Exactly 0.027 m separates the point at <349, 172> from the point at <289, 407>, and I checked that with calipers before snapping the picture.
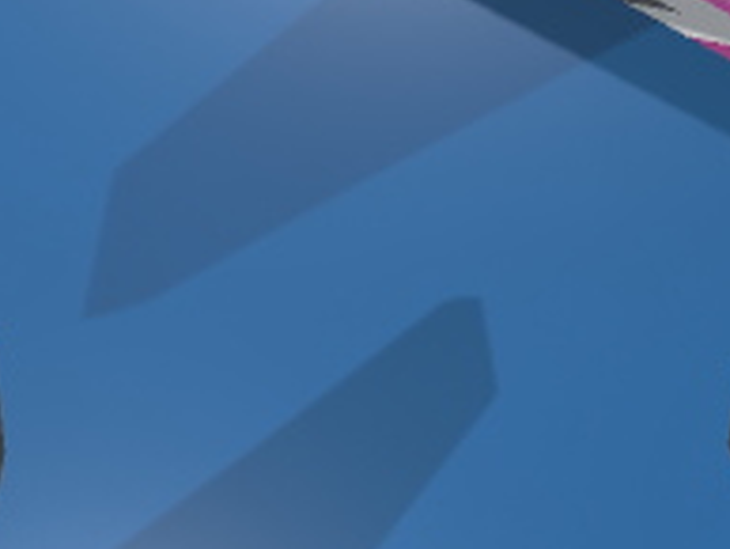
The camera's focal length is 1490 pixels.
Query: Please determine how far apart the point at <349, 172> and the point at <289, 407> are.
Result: 0.027 m
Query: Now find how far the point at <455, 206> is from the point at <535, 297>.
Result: about 0.015 m
